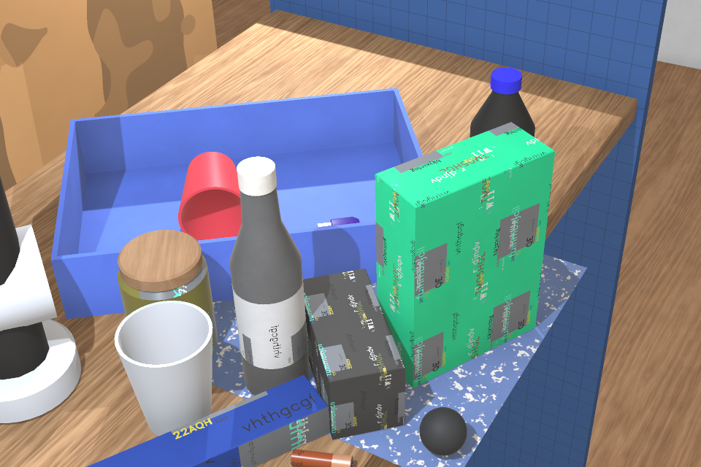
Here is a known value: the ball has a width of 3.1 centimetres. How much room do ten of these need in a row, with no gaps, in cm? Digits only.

31

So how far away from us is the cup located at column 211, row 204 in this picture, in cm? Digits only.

89.3

